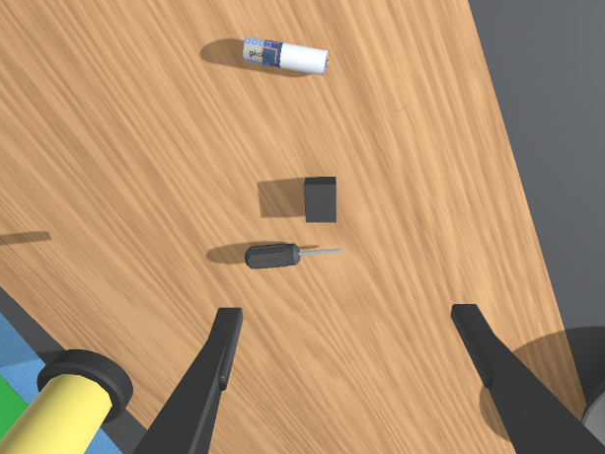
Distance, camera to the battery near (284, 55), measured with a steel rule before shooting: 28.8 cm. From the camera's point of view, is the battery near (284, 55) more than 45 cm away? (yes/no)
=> no
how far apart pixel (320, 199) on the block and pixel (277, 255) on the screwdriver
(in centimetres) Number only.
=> 7.1
